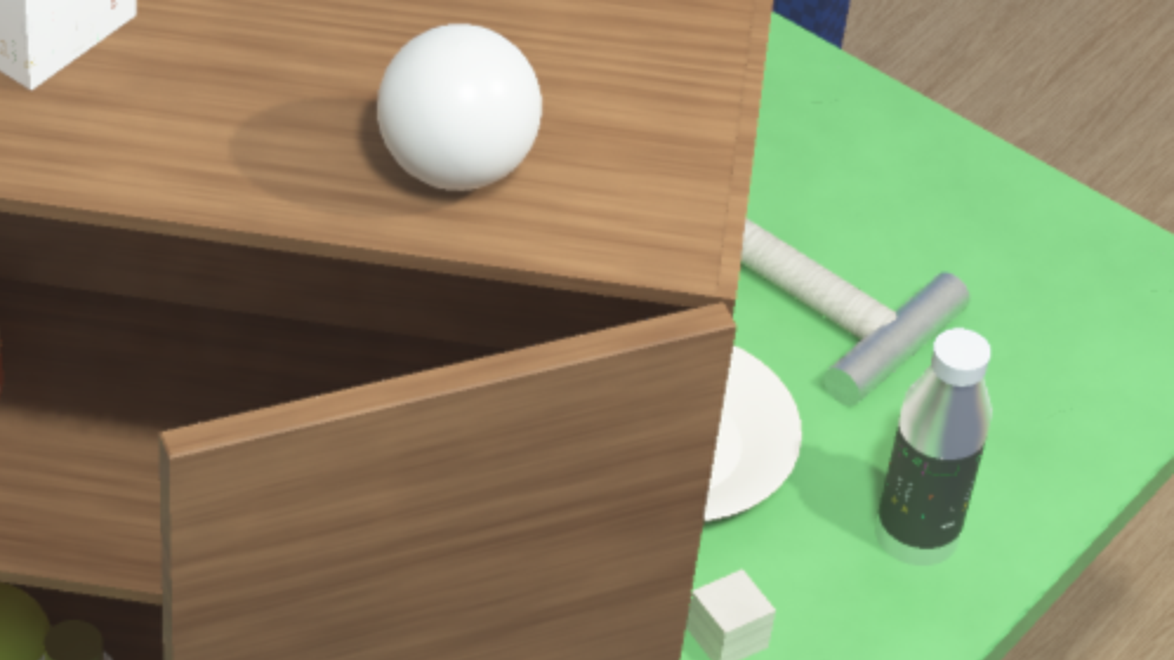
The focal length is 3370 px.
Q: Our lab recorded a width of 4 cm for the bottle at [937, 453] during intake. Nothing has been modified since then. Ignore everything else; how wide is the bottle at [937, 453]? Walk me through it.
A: True size = 4.0 cm (from the question)
So the width is 4.0 cm.
